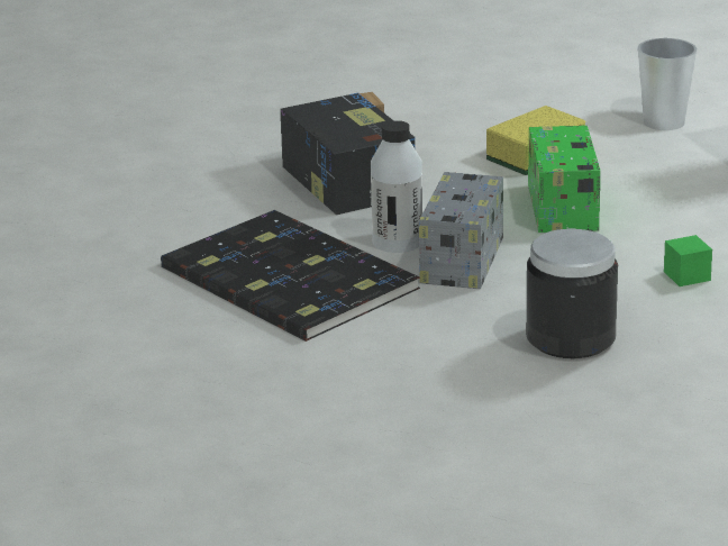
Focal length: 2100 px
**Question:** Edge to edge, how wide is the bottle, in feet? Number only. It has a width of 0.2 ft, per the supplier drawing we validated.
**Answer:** 0.2

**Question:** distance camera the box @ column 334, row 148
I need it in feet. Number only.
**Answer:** 8.6

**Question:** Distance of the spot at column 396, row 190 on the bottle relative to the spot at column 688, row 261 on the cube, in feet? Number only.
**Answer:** 1.2

